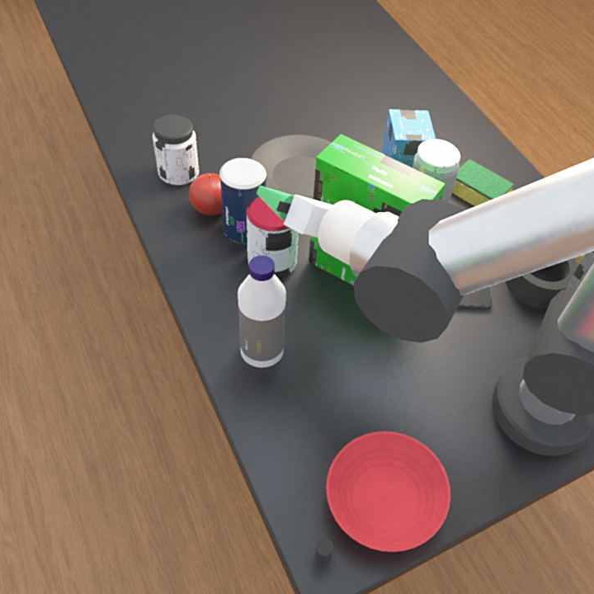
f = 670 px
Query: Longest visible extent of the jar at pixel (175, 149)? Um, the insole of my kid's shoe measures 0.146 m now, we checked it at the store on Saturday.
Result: 0.11 m
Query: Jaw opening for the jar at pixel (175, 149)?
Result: 0.063 m
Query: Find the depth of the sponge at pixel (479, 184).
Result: 1.161 m
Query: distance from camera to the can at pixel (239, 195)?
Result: 0.965 m
